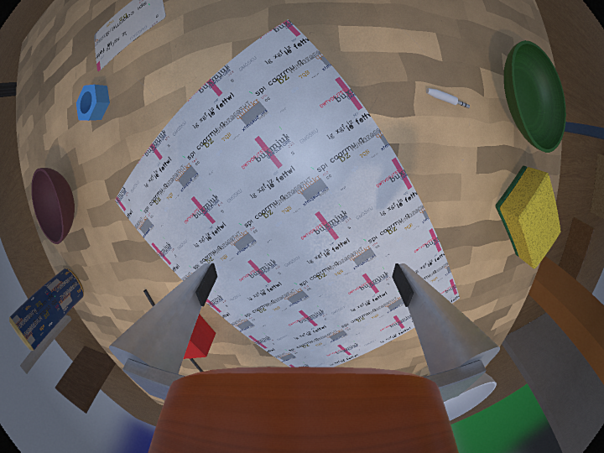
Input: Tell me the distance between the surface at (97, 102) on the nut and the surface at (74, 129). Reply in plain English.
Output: Measured point to point, the surface at (97, 102) on the nut and the surface at (74, 129) are 69mm apart.
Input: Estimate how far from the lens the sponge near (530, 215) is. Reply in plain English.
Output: The depth of the sponge near (530, 215) is 119mm.
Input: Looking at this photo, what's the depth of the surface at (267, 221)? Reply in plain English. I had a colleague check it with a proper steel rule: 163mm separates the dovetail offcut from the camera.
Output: Measured from the camera, the surface at (267, 221) is 164mm away.
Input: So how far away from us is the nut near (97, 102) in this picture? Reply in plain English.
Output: The depth of the nut near (97, 102) is 110mm.
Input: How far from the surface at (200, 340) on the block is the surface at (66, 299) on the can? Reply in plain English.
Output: From the surface at (66, 299) on the can to the surface at (200, 340) on the block it is 219mm.
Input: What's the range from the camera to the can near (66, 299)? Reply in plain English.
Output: The depth of the can near (66, 299) is 171mm.
